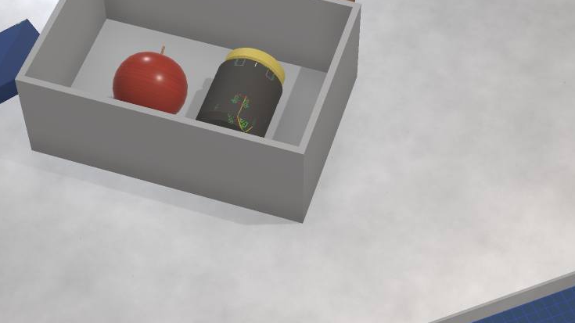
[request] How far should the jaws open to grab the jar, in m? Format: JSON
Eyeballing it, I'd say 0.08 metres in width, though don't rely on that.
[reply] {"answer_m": 0.07}
